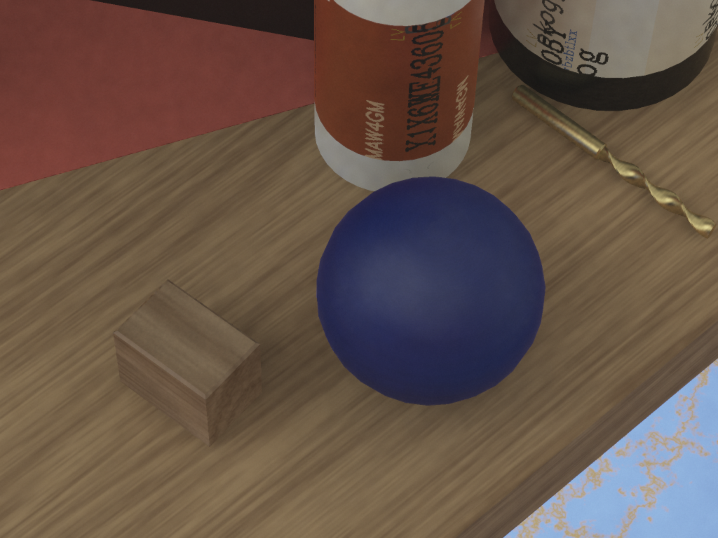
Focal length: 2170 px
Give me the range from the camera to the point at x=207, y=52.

61.6 cm

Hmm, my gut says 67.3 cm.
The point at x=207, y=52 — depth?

61.6 cm

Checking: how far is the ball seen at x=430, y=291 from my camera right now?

51.1 cm

